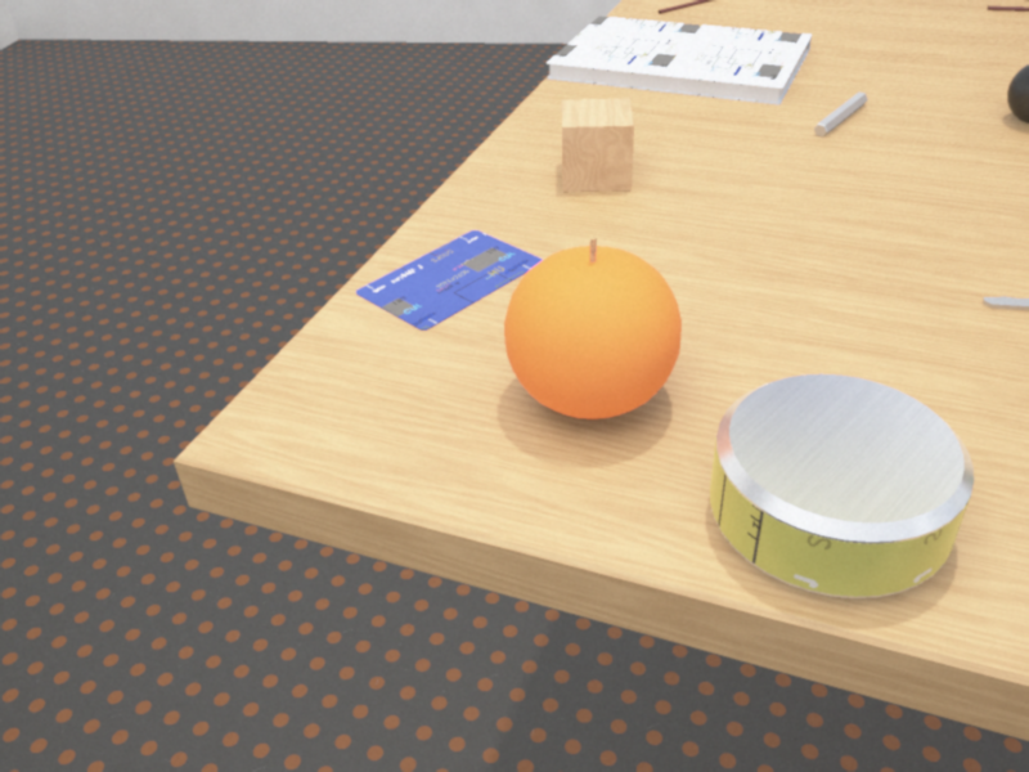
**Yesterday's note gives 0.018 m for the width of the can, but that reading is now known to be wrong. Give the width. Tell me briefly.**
Probably around 0.08 m.

